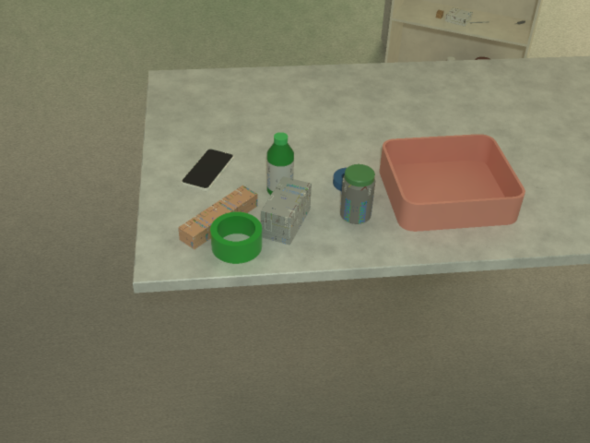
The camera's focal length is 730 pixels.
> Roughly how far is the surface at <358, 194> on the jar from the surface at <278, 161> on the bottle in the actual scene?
0.6 feet.
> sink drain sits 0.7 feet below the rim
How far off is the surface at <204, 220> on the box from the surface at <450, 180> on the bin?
1.9 feet.
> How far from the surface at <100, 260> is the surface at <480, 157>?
4.8 feet.
